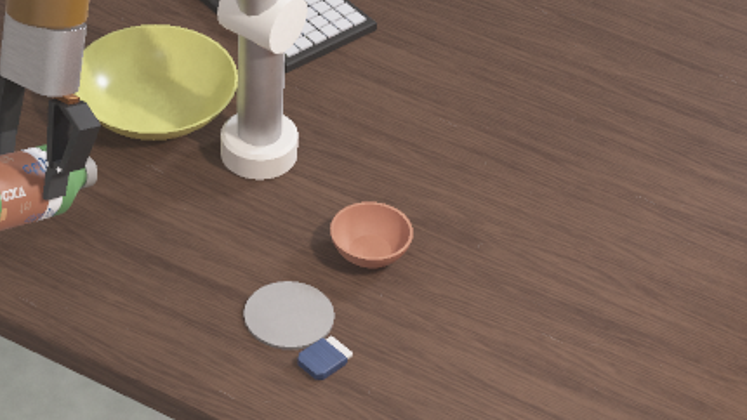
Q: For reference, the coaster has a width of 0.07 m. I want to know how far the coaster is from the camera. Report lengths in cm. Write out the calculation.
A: Actual span = 7.0 cm (as stated)
Endpoints: (245, 315), (332, 315)
Span in the image = 332 - 245 = 87 px
Focal length ≈ 2260 px
Depth = focal length * actual span / span in the image = 2260 * 7.0 / 87 = 181.8 cm
